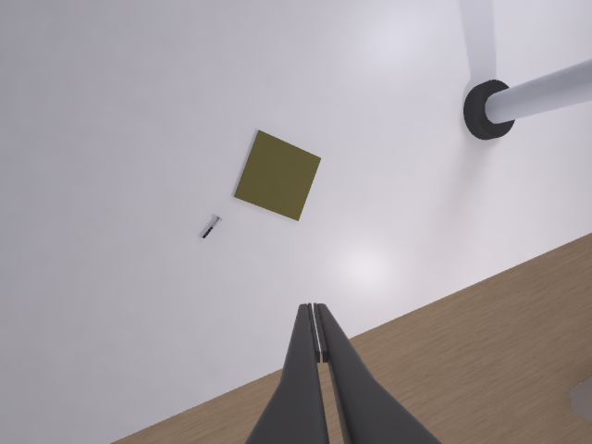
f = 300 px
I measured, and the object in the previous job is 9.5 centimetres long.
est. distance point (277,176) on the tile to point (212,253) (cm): 13.3
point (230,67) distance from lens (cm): 38.1
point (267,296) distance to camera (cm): 41.6
